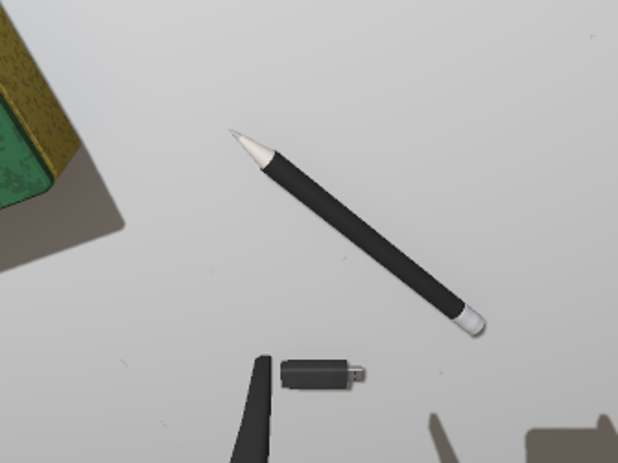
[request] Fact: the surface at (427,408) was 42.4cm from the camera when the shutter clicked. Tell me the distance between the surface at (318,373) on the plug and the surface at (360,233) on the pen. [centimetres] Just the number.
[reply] 9.5
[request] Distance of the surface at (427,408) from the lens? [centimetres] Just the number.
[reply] 42.4
